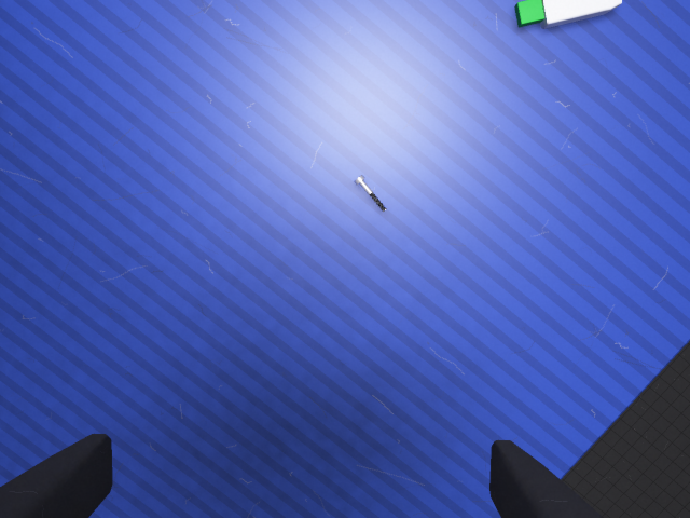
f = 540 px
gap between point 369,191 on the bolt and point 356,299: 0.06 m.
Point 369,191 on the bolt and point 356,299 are 0.06 m apart.
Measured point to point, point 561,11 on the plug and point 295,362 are 0.23 m apart.
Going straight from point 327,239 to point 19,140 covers 0.18 m.
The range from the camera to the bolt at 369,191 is 0.29 m.
